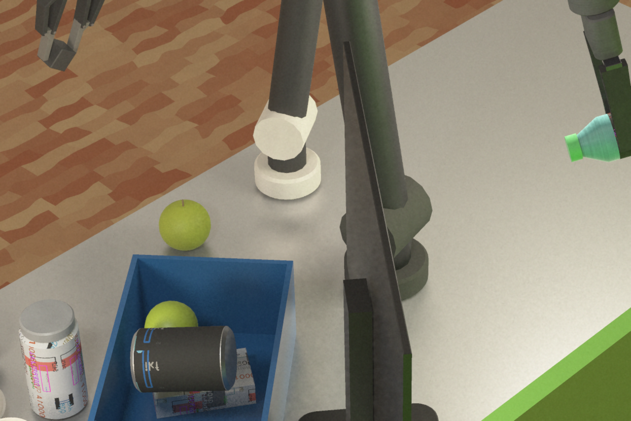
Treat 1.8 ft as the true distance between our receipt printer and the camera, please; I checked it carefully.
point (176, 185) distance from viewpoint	12.2 ft
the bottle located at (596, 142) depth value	6.6 ft
